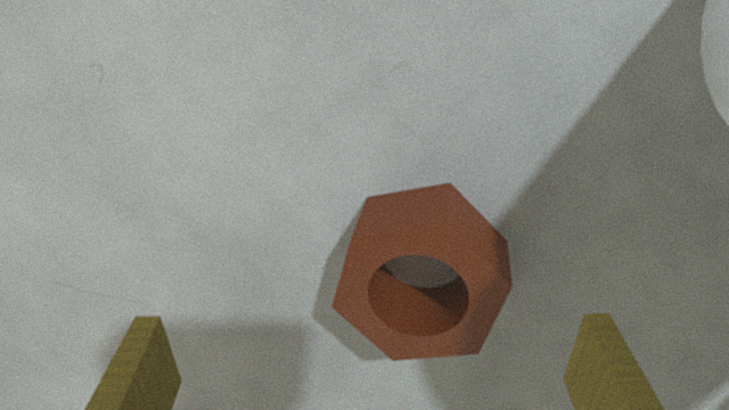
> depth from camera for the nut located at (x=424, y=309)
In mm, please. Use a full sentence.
The depth at the nut located at (x=424, y=309) is 139 mm.
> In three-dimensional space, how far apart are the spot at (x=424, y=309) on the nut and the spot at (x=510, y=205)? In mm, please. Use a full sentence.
Going straight from the spot at (x=424, y=309) on the nut to the spot at (x=510, y=205) covers 36 mm.
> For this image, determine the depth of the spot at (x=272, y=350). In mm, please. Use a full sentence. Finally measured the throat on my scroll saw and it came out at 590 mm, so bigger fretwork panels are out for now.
Measured from the camera, the spot at (x=272, y=350) is 170 mm away.
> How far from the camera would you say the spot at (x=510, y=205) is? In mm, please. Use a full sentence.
The spot at (x=510, y=205) is at a depth of 131 mm.
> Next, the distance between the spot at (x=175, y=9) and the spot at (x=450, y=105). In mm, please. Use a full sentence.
The Euclidean distance from the spot at (x=175, y=9) to the spot at (x=450, y=105) measures 69 mm.
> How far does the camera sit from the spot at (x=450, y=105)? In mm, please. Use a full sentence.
The spot at (x=450, y=105) has a depth from the camera of 122 mm.
